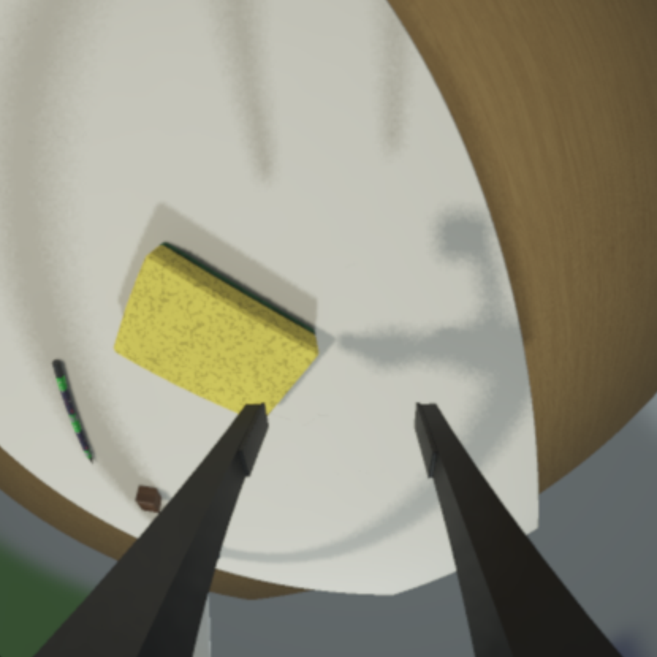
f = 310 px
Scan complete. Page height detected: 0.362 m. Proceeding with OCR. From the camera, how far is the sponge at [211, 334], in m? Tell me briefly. 0.163 m.
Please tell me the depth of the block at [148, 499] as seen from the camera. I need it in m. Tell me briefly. About 0.262 m.
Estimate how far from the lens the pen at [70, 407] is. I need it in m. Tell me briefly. About 0.201 m.
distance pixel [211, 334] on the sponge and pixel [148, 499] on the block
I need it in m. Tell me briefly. roughly 0.247 m
